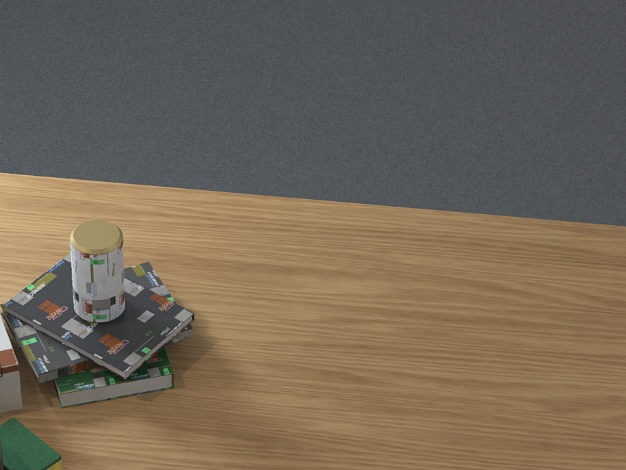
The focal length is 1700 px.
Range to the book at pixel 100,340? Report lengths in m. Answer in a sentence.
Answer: Seen from the camera, the book at pixel 100,340 lies at a depth of 2.14 meters.
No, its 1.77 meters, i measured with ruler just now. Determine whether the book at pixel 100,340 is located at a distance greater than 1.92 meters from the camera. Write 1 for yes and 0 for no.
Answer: 0
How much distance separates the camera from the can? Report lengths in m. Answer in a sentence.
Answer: The distance from the camera to the can is 1.74 meters.
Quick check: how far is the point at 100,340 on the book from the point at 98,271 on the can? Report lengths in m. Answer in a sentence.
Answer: Taking depth into account, the point at 100,340 on the book and the point at 98,271 on the can are 0.08 meters apart.
